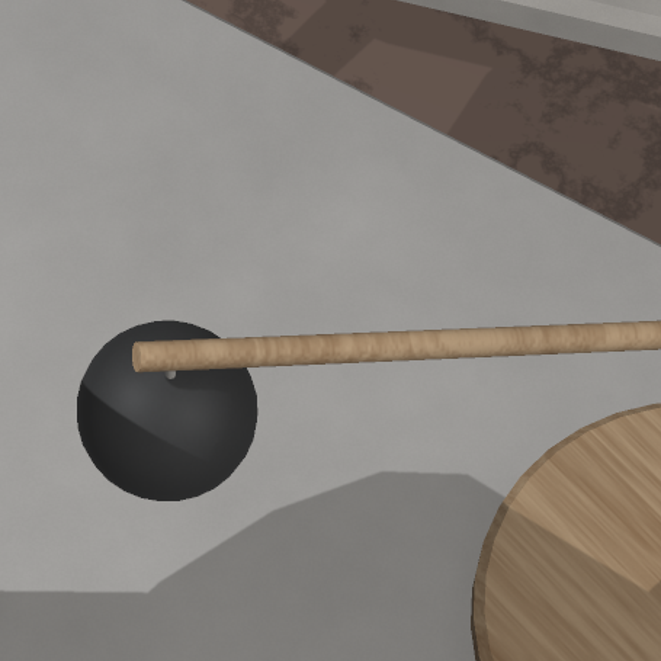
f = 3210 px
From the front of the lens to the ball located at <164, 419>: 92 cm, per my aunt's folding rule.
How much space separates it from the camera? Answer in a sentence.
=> The distance between the lens and the ball located at <164, 419> is 92 cm.
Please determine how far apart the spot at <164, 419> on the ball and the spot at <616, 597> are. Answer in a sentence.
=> The 3D distance between the spot at <164, 419> on the ball and the spot at <616, 597> comes to 31.9 cm.
